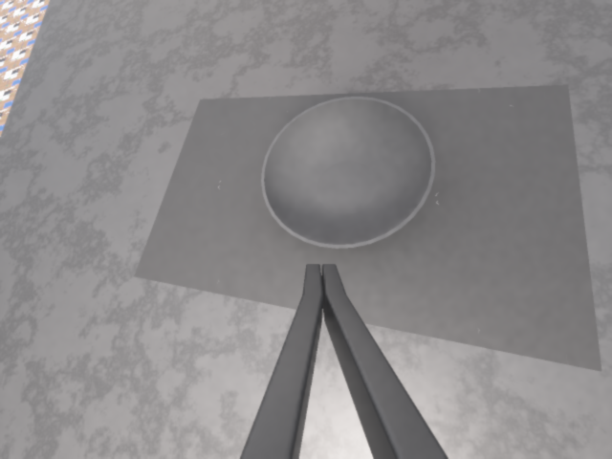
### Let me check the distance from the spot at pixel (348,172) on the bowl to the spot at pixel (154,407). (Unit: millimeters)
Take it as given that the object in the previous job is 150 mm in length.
Roughly 311 mm

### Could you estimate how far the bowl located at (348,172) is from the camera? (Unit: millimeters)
Roughly 288 mm

